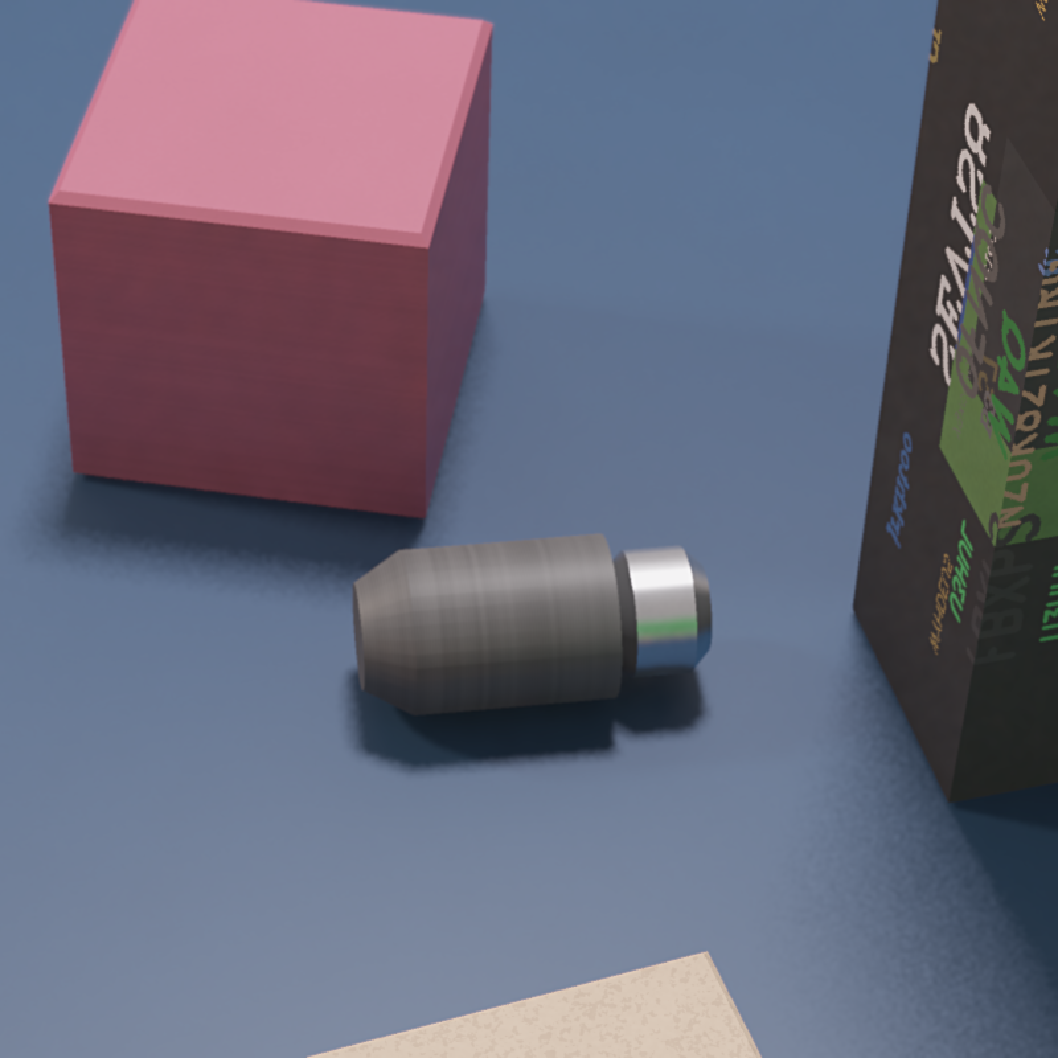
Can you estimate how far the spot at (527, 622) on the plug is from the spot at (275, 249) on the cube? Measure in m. 0.065
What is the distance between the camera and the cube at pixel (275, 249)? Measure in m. 0.465
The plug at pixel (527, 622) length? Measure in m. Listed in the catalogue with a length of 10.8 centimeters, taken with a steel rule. 0.108
